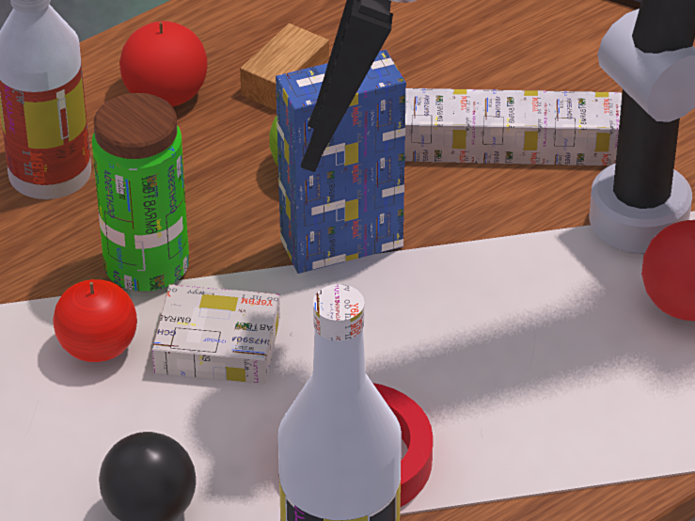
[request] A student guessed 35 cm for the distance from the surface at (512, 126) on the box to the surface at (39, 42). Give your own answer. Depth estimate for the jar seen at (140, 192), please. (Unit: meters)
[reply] About 1.84 m.
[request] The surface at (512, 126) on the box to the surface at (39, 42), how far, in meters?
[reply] About 0.38 m, straight-line.
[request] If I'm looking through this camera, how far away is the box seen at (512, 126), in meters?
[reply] It's about 1.99 m away.
